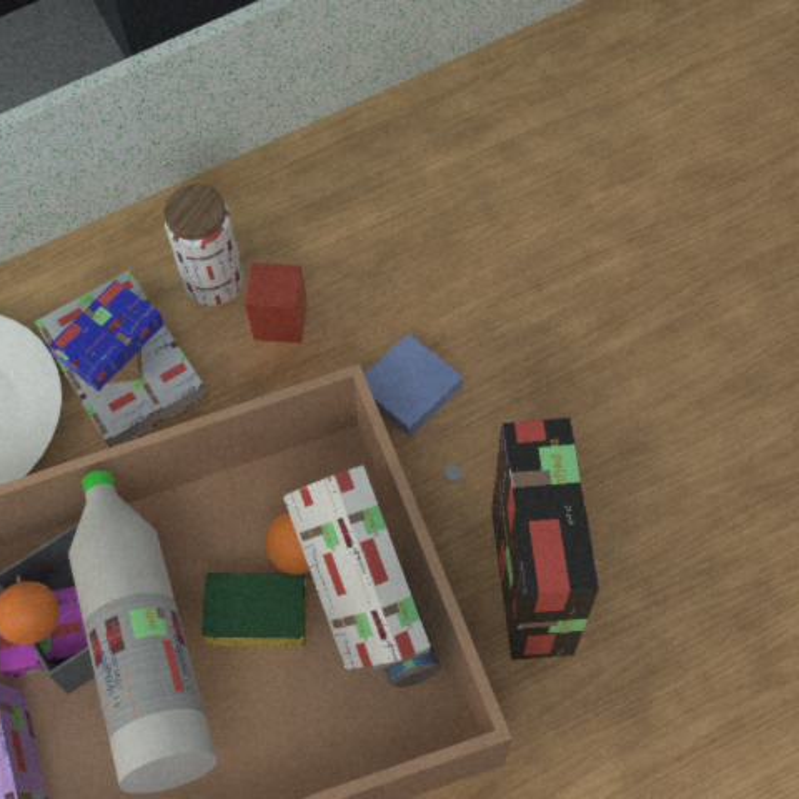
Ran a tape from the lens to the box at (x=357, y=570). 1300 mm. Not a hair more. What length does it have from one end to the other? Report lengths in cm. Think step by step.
Depth = 130.0 cm (as stated)
Endpoints: (323, 480), (389, 661)
Apparent size = sqrt((389 - 323)**2 + (661 - 480)**2) = 193 px
Focal length ~ 1270 px
Actual size = depth * apparent size / focal length = 130.0 * 193 / 1270 = 19.8 cm
